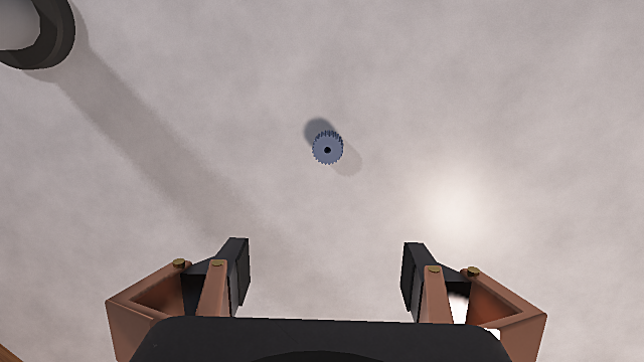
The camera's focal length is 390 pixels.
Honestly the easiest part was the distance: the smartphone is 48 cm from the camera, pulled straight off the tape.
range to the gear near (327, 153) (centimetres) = 36.9
